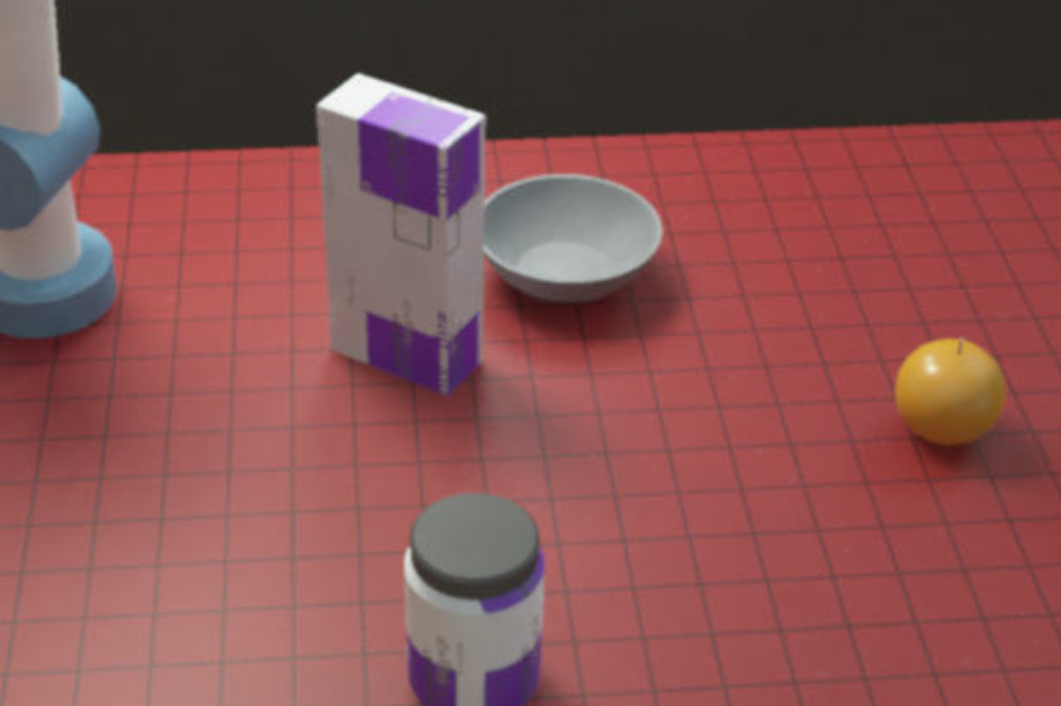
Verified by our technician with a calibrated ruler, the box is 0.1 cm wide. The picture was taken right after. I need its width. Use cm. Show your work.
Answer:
0.1 cm can't be right, so I'll go by the picture.
Depth ≈ 109.9 cm
Endpoints: (324, 235), (483, 235)
Apparent span = 483 - 324 = 159 px
Focal length ≈ 1850 px
Actual span = depth · apparent span / focal length = 109.9 · 159 / 1850 = 9.4 cm
